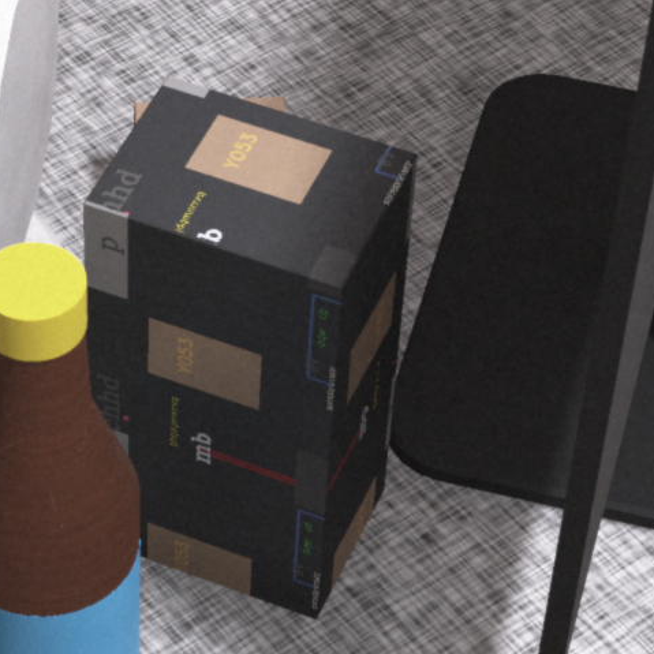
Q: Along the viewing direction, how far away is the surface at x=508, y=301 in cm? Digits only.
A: 112.7
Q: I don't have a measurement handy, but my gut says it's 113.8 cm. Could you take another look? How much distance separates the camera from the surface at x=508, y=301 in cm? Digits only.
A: 112.7
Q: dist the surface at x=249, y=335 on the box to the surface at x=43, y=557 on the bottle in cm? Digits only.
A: 11.5
